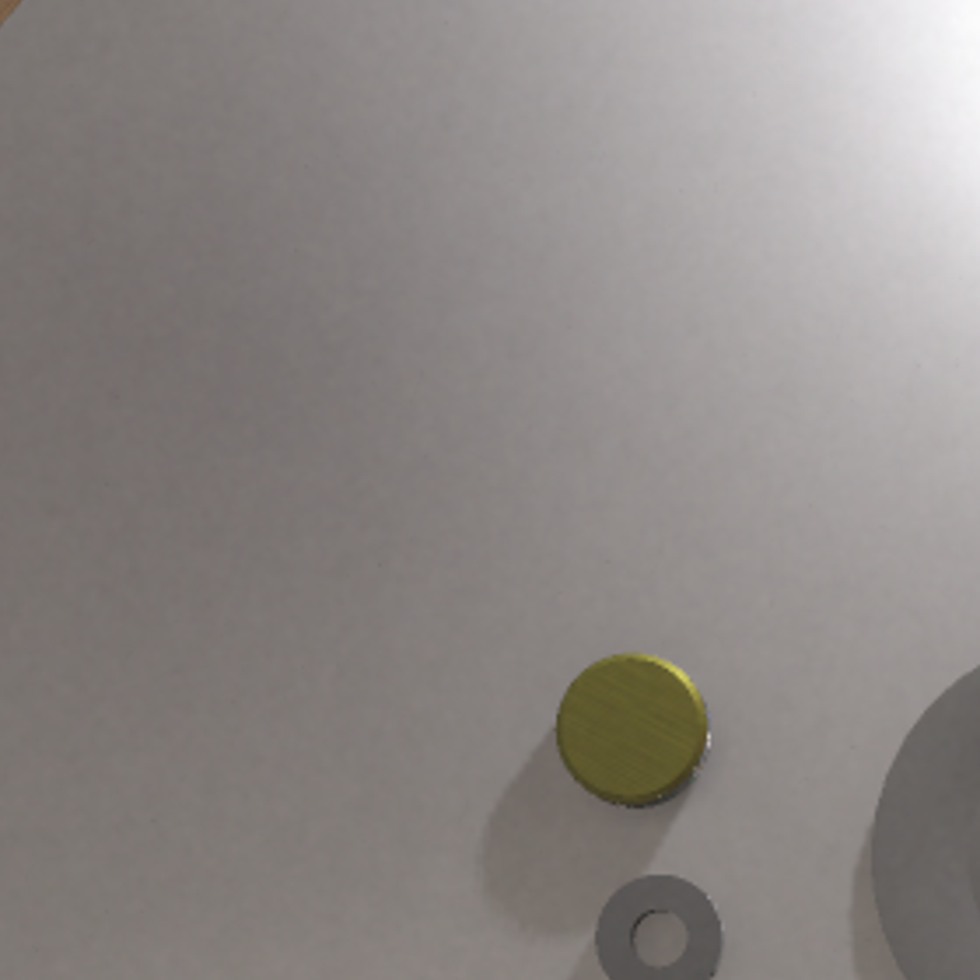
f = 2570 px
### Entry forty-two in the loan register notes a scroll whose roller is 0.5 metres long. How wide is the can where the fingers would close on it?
0.09 metres

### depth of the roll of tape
1.43 metres

